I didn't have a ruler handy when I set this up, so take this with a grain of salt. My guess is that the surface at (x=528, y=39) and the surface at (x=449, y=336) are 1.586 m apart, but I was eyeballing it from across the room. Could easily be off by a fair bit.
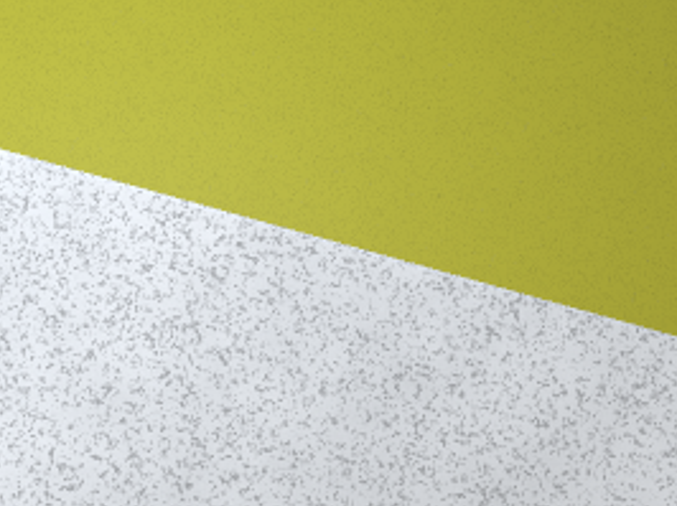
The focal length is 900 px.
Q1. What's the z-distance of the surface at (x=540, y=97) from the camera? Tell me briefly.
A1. The camera is 1.354 m from the surface at (x=540, y=97).

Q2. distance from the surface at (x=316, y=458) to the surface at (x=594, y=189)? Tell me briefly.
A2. Looks like 1.117 m.

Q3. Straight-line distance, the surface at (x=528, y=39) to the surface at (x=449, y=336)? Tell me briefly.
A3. Looks like 1.165 m.

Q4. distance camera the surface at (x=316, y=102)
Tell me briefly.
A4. It's 1.326 m away.

